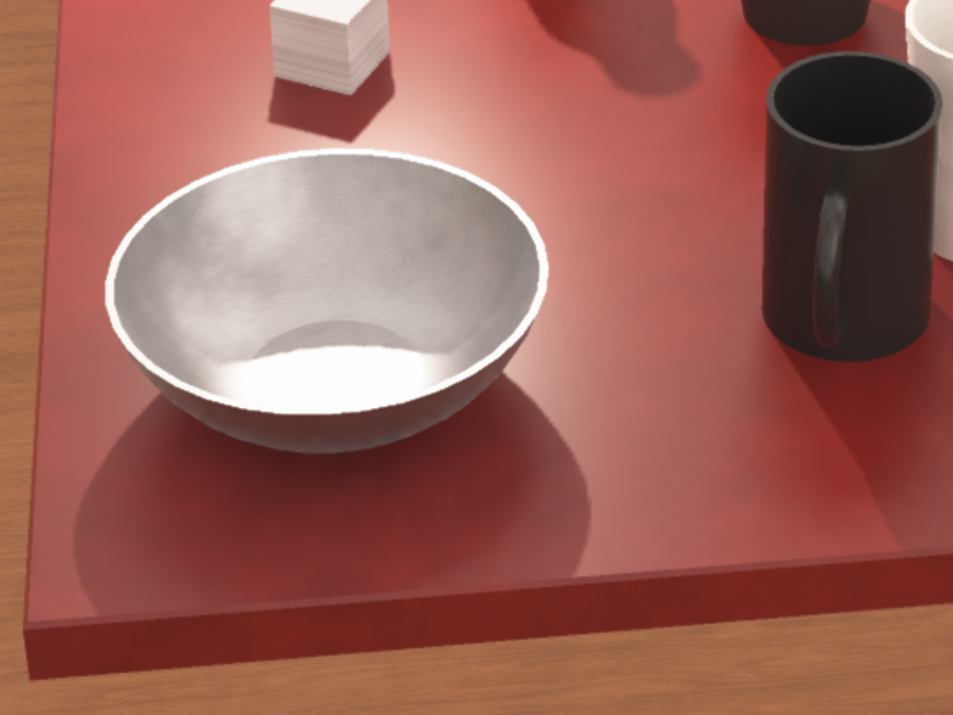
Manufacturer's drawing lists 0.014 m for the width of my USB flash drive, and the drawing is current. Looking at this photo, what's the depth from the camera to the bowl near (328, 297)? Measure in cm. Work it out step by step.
Actual size ≈ 17.3 cm
Opposite edges: (112, 319), (545, 283)
Size in the image = √((545 - 112)² + (319 - 283)²) = 434 px
Focal length ≈ 3460 px
Distance from the camera = focal length · actual size / size in the image = 3460 · 17.3 / 434 = 137.9 cm
